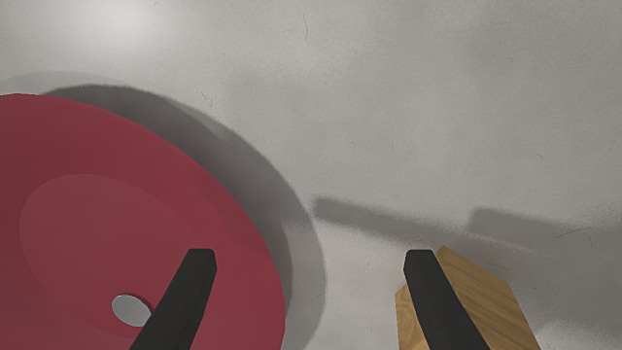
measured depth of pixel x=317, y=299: 18 centimeters
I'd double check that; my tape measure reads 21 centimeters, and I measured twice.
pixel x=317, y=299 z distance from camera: 21 centimeters
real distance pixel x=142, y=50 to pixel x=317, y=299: 15.8 centimeters
